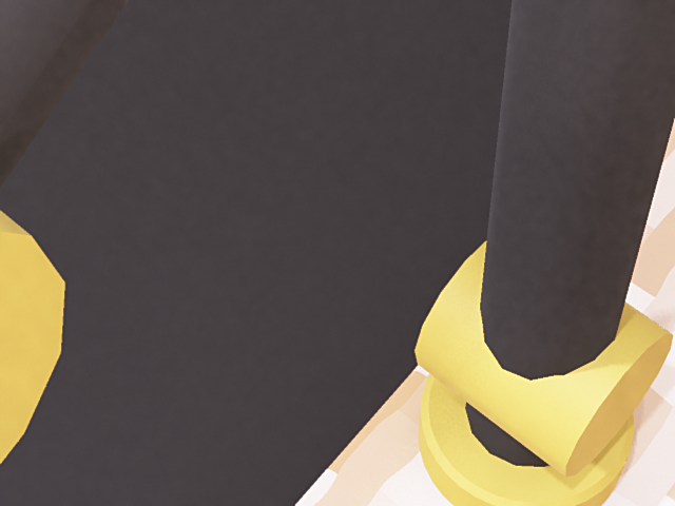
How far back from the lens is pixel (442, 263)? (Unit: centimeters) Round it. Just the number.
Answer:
187
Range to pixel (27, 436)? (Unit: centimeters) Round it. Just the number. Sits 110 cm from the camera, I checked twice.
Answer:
110
